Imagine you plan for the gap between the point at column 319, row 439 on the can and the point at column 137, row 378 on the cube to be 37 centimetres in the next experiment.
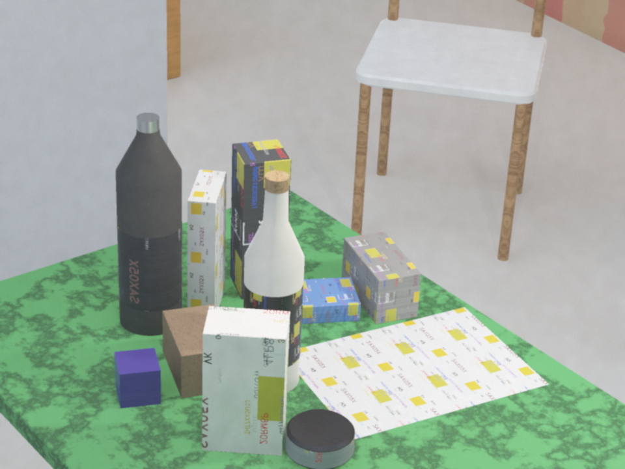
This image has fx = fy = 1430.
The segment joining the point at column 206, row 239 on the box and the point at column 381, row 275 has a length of 25 centimetres.
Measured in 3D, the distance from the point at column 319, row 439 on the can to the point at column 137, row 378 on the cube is 25 centimetres.
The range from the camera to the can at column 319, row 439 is 173 centimetres.
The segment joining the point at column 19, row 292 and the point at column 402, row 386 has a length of 58 centimetres.
